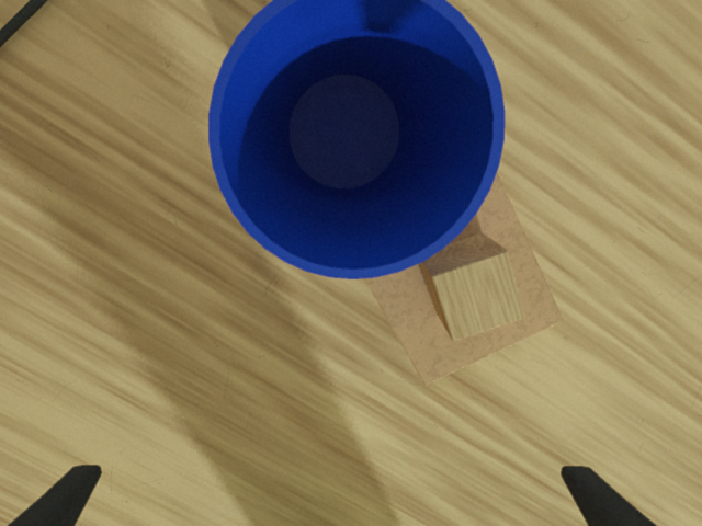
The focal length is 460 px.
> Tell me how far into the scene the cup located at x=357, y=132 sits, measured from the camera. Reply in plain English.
It's 20.1 centimetres away.
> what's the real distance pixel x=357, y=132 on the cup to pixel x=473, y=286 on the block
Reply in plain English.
~8.4 centimetres
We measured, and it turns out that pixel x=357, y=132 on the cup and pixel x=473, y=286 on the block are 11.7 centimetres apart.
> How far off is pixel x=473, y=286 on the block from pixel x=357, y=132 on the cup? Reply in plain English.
I get 11.7 centimetres.
